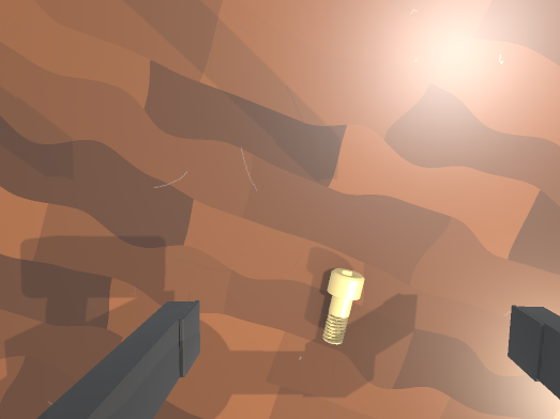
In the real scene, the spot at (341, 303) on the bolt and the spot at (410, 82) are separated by 4 in, point to point.
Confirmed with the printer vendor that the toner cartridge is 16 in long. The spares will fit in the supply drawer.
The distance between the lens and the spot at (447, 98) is 7.8 in.
